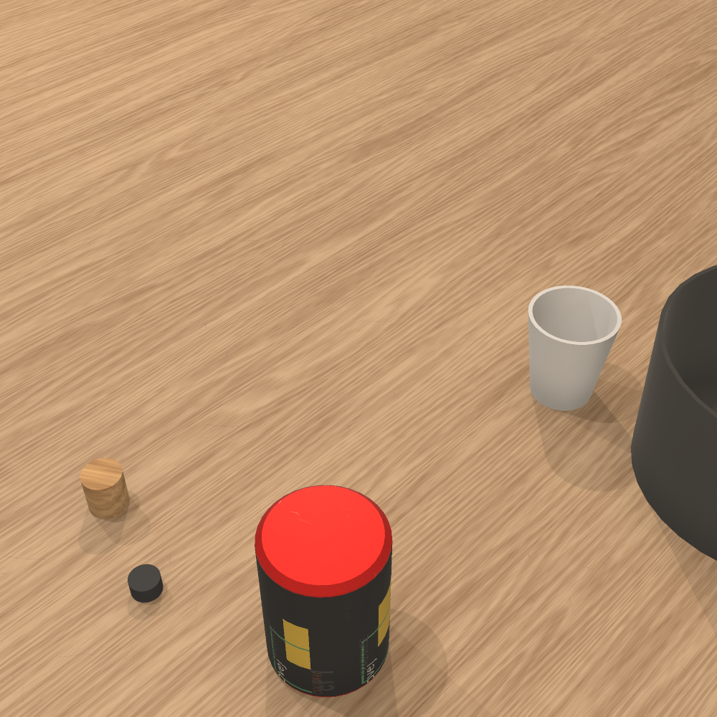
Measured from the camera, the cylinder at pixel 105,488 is 65.3 centimetres away.
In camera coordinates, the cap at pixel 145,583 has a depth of 62.1 centimetres.
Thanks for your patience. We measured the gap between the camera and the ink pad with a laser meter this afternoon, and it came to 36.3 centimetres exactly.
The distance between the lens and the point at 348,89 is 112.9 centimetres.
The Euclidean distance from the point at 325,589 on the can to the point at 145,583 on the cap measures 16.7 centimetres.
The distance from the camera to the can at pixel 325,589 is 50.4 centimetres.
